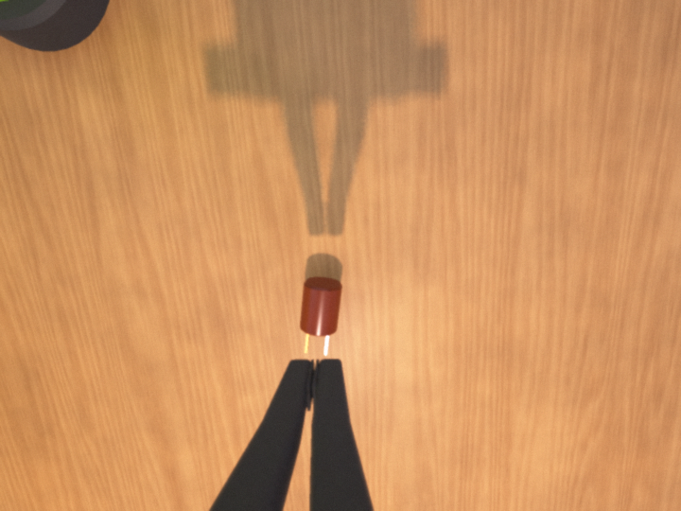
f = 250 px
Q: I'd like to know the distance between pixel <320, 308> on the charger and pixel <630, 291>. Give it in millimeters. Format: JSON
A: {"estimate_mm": 210}
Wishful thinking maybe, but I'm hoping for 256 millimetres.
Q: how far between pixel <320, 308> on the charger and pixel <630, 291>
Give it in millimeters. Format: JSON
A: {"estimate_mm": 210}
